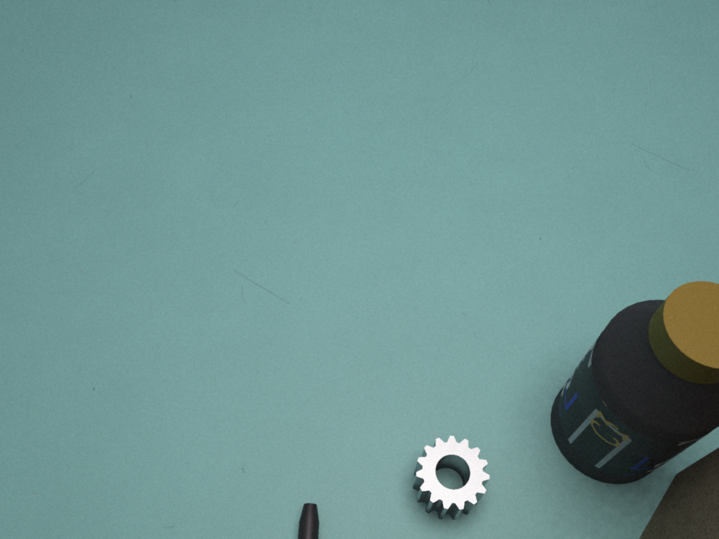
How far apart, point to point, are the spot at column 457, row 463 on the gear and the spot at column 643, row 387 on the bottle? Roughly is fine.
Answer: 9 cm
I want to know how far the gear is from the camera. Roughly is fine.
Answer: 29 cm
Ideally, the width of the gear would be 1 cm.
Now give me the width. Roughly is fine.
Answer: 3 cm
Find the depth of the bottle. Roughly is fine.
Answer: 24 cm
